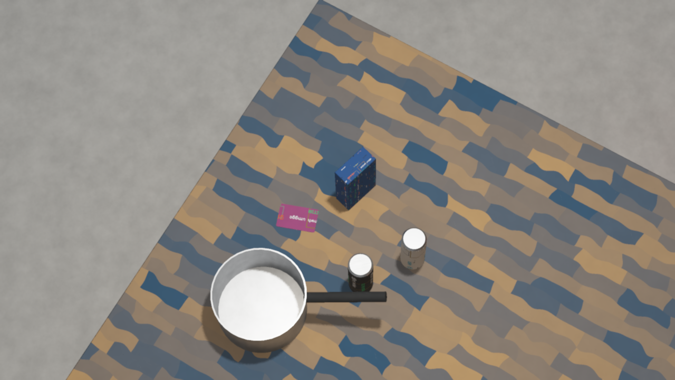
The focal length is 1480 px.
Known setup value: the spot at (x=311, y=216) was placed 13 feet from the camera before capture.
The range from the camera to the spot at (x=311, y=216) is 13 feet.
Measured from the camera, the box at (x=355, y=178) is 12.5 feet away.
